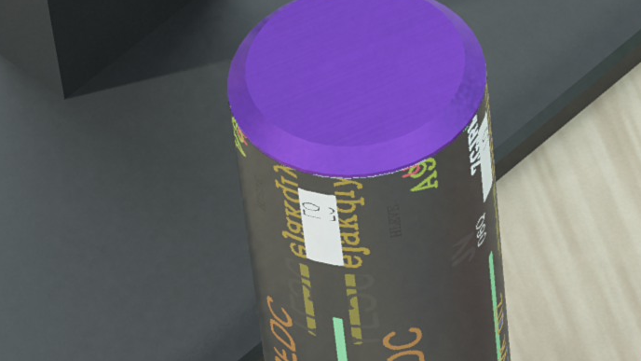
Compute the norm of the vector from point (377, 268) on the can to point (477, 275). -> Roughly 3 centimeters
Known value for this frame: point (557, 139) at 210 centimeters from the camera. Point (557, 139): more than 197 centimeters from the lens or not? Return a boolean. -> True
